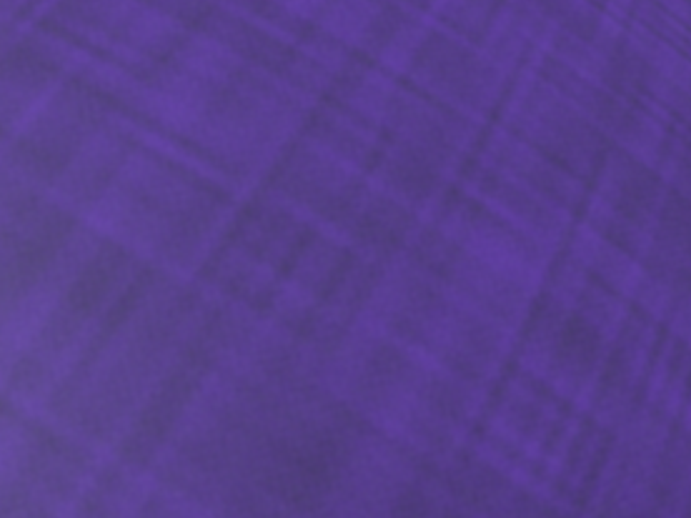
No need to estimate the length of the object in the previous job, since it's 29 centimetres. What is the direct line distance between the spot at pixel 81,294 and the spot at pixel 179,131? 3 centimetres.
